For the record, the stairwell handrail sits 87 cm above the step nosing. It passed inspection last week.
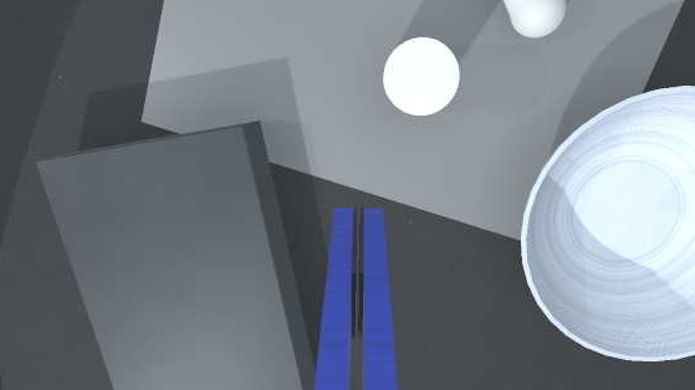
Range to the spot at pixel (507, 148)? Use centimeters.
about 29.5 centimeters

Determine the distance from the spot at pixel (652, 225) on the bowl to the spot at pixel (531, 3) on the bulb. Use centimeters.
about 17.1 centimeters

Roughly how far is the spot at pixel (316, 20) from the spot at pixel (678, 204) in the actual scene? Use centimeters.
about 26.7 centimeters

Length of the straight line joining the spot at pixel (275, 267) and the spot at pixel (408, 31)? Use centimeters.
about 17.1 centimeters

